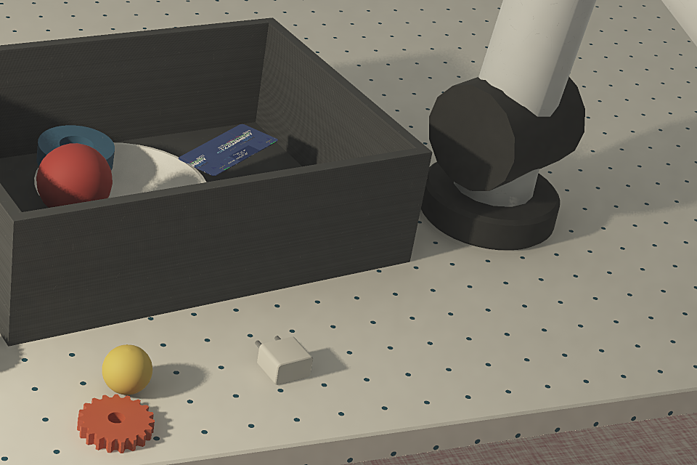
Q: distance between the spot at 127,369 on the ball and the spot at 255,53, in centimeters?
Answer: About 50.6 cm, straight-line.
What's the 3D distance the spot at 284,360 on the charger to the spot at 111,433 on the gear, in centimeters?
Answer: I get 16.5 cm.
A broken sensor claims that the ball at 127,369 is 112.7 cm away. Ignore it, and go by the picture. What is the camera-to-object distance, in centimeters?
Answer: Somewhere near 116.9 cm.
